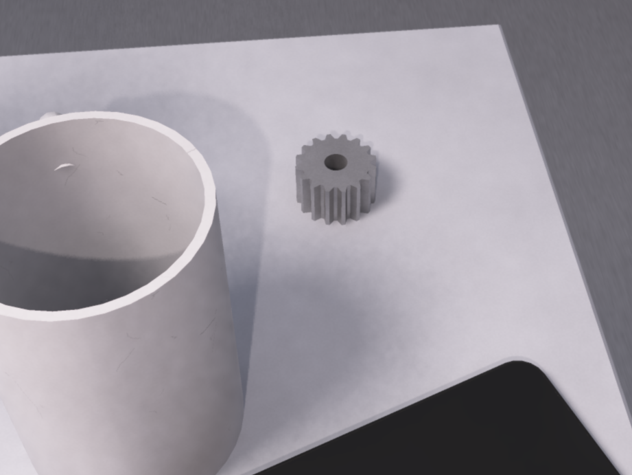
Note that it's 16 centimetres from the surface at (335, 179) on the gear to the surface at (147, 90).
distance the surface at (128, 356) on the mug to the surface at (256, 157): 25 centimetres
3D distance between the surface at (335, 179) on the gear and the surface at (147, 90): 16 centimetres
